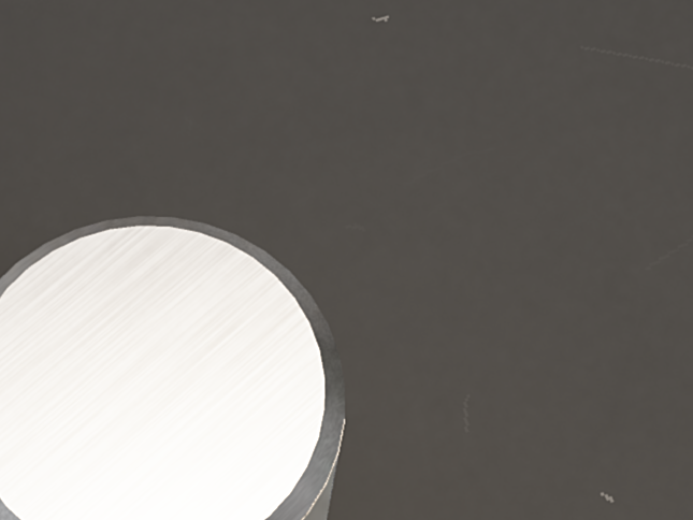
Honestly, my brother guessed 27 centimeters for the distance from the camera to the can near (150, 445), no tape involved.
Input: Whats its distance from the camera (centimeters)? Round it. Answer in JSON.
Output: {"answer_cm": 31}
